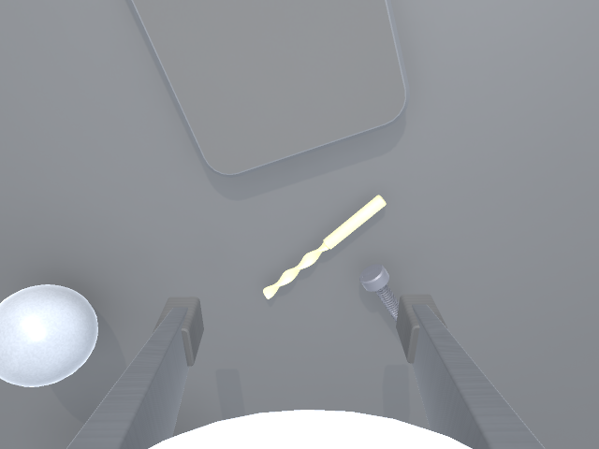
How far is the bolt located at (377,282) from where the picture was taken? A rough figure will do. 0.16 m
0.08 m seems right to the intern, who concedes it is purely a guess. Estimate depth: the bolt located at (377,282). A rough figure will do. 0.16 m
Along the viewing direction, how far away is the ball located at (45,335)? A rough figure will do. 0.15 m
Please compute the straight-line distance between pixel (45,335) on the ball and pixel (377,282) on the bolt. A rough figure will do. 0.13 m
